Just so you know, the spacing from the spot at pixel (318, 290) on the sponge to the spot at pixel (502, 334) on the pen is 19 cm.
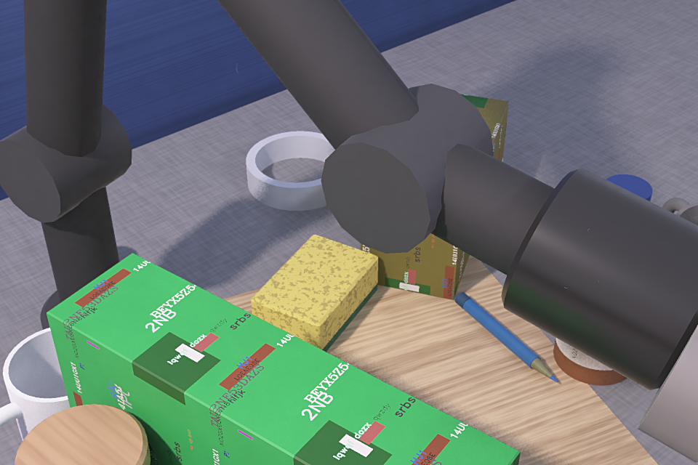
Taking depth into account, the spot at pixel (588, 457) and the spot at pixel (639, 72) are 75.3 cm apart.
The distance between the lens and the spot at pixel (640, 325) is 56.1 cm.
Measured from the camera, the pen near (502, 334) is 100 cm away.
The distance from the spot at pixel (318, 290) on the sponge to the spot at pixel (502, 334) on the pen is 19 cm.
